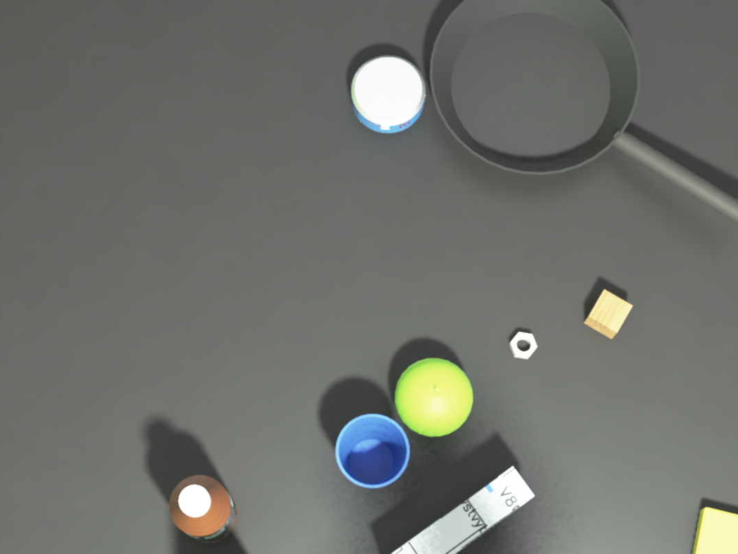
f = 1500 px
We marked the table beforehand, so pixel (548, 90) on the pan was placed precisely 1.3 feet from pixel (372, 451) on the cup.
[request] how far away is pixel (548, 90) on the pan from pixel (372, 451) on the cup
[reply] 1.3 feet
